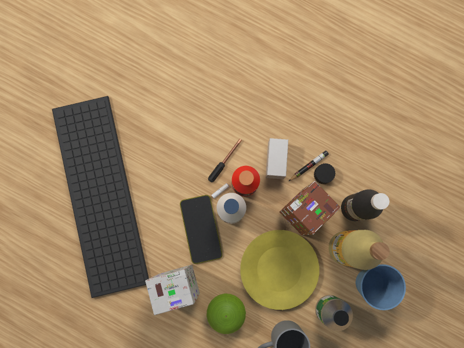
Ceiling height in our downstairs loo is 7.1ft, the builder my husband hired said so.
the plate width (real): 0.6ft.
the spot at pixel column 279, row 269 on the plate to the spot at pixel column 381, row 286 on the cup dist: 0.7ft.
